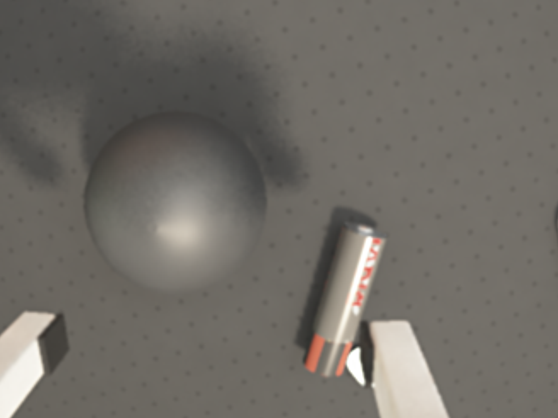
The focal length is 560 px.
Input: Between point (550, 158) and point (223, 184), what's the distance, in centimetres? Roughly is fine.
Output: 15
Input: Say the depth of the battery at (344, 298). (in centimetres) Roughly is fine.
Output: 22
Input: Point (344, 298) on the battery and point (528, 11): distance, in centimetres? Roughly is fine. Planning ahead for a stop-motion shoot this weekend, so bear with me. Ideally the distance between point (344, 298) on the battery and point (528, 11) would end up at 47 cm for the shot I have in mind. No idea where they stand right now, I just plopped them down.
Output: 14
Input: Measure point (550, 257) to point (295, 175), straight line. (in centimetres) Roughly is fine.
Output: 12
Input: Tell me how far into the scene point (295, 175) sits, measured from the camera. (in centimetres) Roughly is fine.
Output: 23
